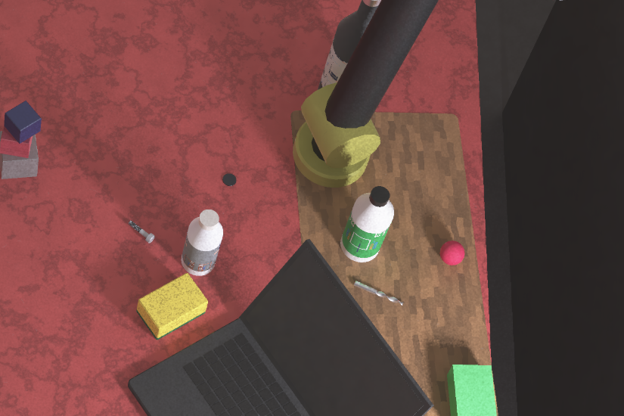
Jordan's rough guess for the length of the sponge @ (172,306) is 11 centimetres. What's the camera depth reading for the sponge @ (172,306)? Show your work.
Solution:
Actual size ≈ 9.9 cm
Opposite edges: (144, 321), (200, 290)
Size in the image = √((200 − 144)² + (321 − 290)²) = 64 px
Focal length ≈ 1950 px
Depth = focal length × actual size ÷ size in the image = 1950 × 9.9 ÷ 64 = 301.6 cm
